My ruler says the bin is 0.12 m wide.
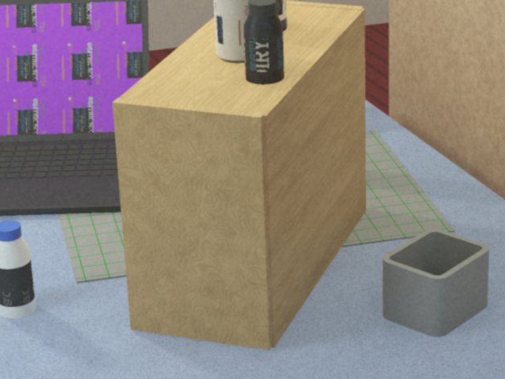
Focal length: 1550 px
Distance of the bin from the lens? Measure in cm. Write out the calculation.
Real size = 12.0 cm (given)
Opposite edges: (383, 281), (487, 284)
Size in the image = sqrt((487 - 383)^2 + (284 - 281)^2) = 104 px
Depth = focal length * real size / size in the image = 1550 * 12.0 / 104 = 178.8 cm
